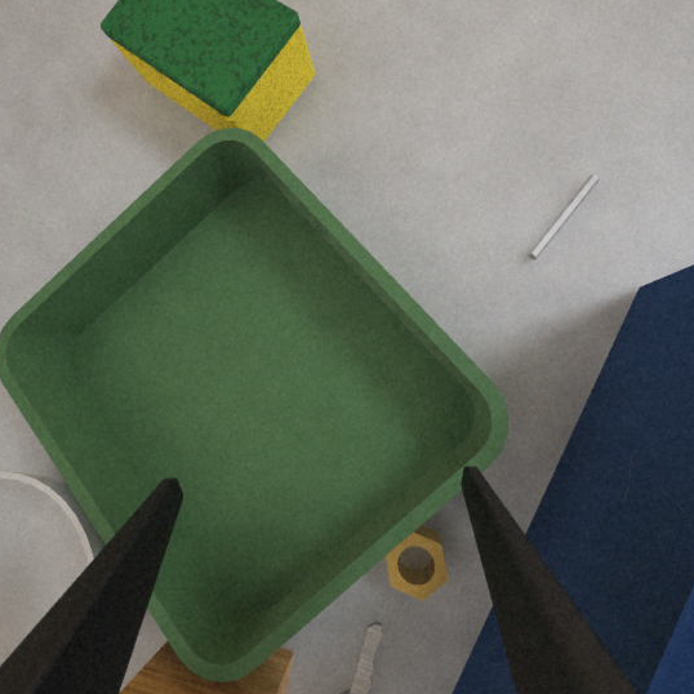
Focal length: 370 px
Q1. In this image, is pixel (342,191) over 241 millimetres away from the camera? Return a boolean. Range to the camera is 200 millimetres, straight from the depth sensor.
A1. false

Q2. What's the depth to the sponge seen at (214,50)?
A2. That's 179 millimetres.

